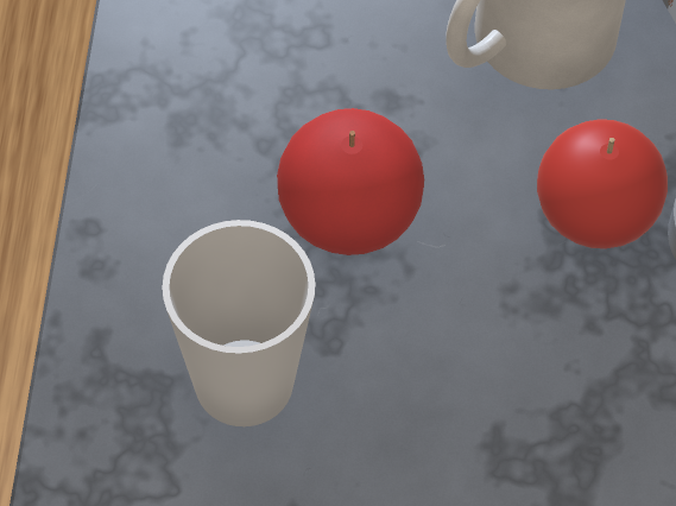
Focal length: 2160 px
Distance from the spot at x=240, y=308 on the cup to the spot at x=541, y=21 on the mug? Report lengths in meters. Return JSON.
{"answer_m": 0.205}

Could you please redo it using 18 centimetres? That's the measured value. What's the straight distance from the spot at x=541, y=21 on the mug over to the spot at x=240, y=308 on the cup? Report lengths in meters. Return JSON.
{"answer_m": 0.18}

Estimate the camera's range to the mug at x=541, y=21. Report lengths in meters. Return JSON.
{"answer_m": 0.918}

